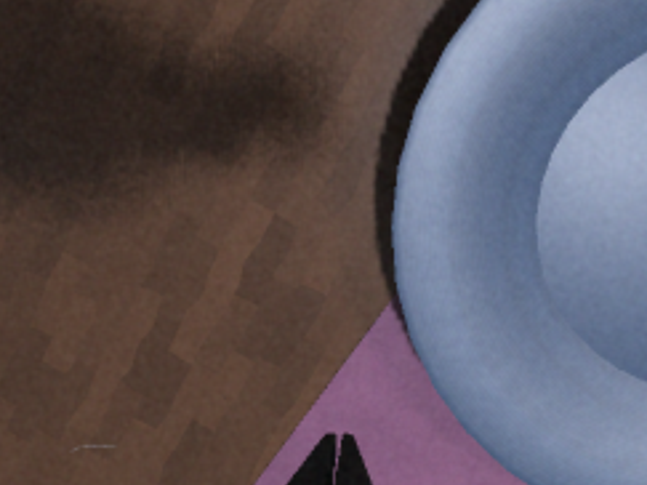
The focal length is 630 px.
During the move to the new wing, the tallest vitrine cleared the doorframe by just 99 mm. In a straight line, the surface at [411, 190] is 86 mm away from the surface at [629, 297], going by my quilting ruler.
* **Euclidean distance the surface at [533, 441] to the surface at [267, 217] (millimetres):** 118
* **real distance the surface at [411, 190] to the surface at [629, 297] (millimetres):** 86
